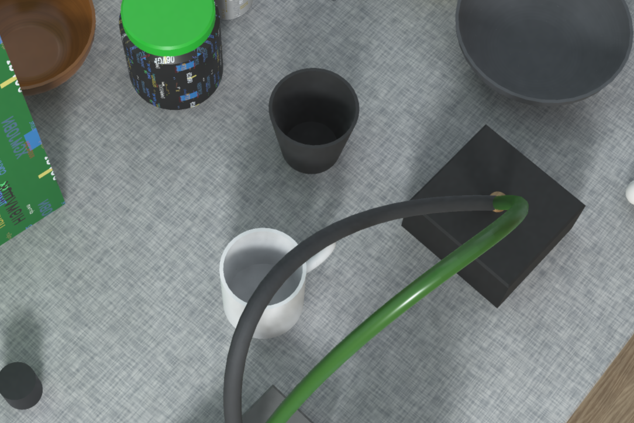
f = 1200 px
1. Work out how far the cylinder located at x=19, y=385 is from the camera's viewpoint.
0.962 meters
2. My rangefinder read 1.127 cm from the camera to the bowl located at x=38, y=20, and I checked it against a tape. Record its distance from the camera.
Roughly 1.127 meters. The 1.127 cm figure must have the wrong number or unit.
